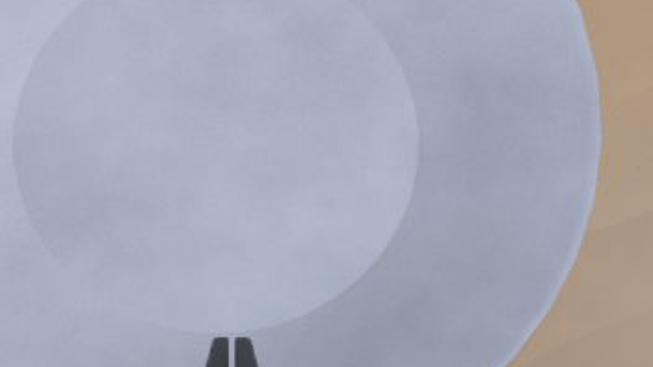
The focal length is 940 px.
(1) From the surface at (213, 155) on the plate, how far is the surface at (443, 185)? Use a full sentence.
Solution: A straight line from the surface at (213, 155) on the plate to the surface at (443, 185) would be 6.4 cm long.
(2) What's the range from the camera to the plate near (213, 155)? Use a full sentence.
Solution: The plate near (213, 155) sits 25.6 cm from the camera.
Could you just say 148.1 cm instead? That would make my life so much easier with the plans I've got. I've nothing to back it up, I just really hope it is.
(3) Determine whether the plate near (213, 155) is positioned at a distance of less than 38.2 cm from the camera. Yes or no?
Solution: yes
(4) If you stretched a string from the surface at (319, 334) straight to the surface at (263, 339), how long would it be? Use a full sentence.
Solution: A straight line from the surface at (319, 334) to the surface at (263, 339) would be 1.7 cm long.
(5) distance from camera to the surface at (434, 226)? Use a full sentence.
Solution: The surface at (434, 226) has a depth from the camera of 26.8 cm.
